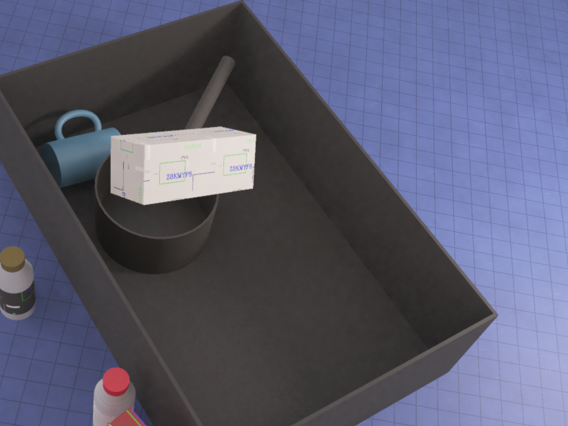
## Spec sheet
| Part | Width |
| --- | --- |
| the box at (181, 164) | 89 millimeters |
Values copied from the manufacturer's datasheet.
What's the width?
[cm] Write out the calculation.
True size = 8.9 cm, as given
There's nothing to calculate: the width is 8.9 cm.
